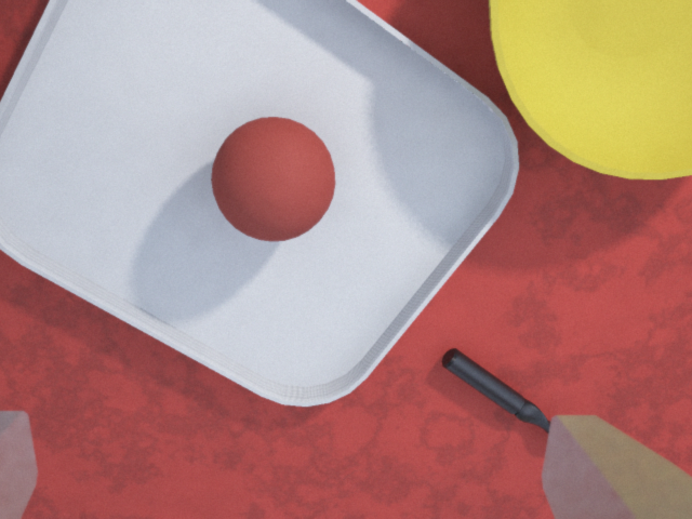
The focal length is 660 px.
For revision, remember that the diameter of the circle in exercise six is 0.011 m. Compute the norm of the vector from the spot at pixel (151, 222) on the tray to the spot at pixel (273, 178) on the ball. About 0.094 m
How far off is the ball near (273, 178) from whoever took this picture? About 0.275 m
